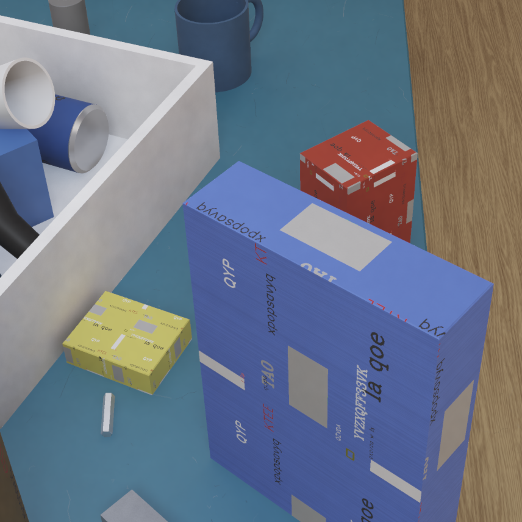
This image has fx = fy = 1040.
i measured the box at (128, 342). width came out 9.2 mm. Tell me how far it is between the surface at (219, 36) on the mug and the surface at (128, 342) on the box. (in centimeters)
42.4 centimetres.
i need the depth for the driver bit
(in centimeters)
86 centimetres.
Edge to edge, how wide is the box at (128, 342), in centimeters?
9.2 mm can't be right. It looks like about 9.2 centimetres.
